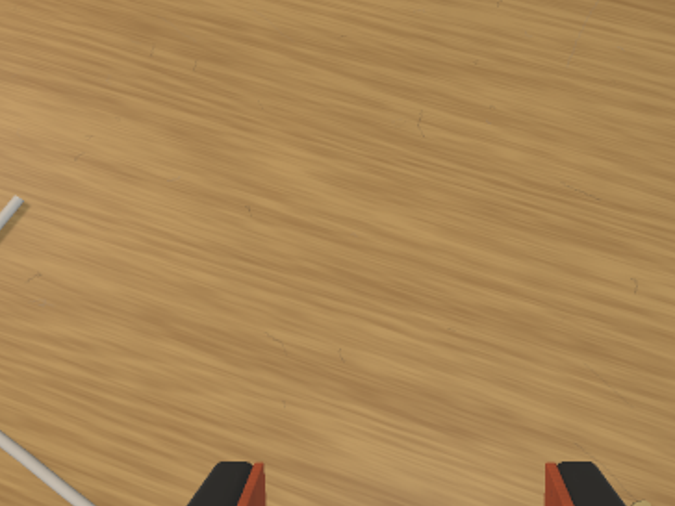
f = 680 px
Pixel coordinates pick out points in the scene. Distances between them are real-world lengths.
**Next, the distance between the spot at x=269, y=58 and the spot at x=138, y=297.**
My estimate is 12.2 cm.

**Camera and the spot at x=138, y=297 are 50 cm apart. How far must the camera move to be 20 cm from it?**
Going by the figure you gave, it's 30 cm.

